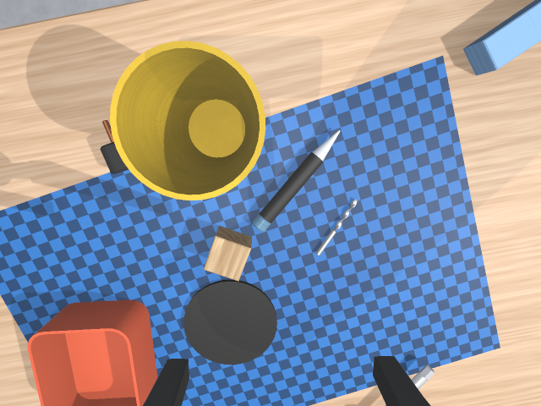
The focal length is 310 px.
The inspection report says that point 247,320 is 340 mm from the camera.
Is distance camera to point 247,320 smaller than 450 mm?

yes

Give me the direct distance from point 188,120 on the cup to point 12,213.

205 mm

